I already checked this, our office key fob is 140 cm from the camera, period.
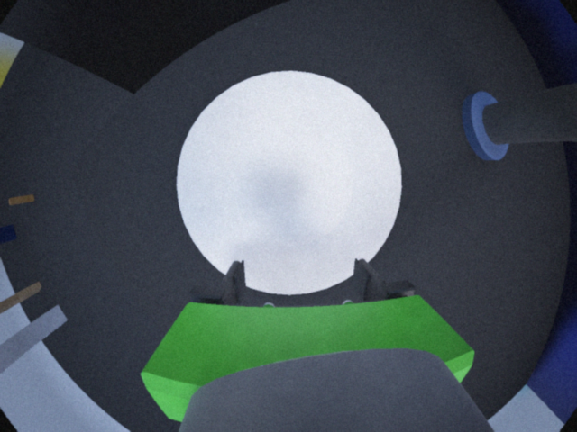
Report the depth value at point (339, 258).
19.1 cm
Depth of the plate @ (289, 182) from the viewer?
18.8 cm
